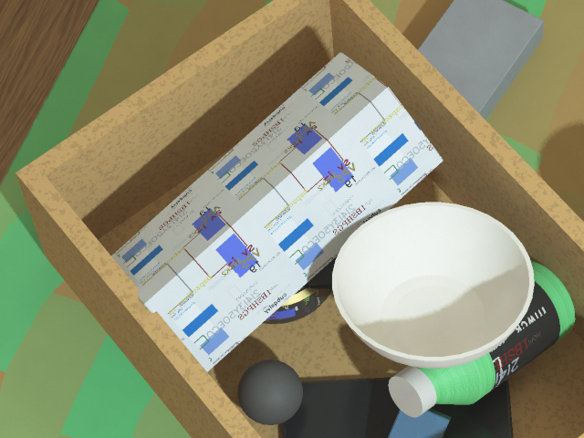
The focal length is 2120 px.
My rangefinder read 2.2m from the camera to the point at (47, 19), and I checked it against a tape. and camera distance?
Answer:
2.2m
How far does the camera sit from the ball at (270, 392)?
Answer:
1.2m
